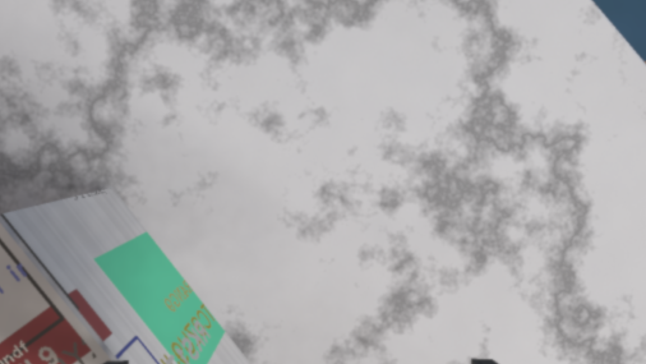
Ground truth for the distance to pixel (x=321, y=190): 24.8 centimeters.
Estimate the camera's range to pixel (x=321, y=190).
24.8 centimeters
